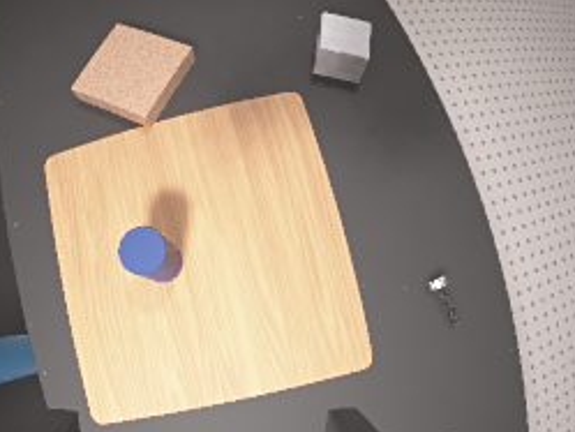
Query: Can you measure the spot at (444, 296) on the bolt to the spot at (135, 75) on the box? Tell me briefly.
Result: Estimated: 38 centimetres.
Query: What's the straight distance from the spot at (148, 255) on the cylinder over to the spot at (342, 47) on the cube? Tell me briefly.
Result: Close to 27.5 centimetres.
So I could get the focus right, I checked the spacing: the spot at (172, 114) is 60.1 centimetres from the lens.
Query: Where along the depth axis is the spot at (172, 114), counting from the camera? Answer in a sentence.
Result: No need to estimate: it's 60.1 centimetres.
